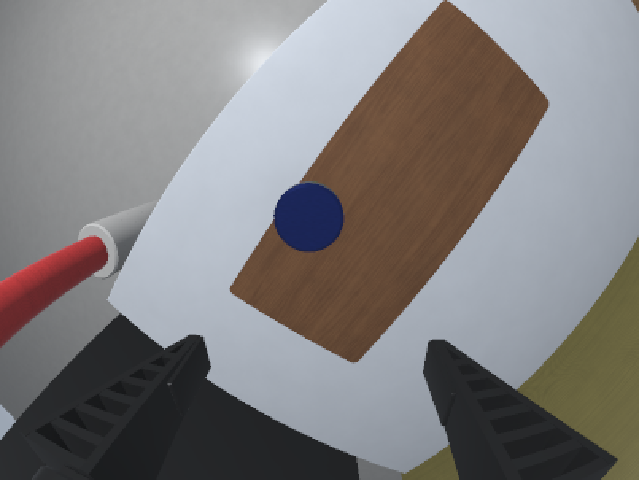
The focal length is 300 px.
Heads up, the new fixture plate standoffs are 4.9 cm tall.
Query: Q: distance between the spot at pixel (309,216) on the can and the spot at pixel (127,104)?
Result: About 136.2 cm, straight-line.
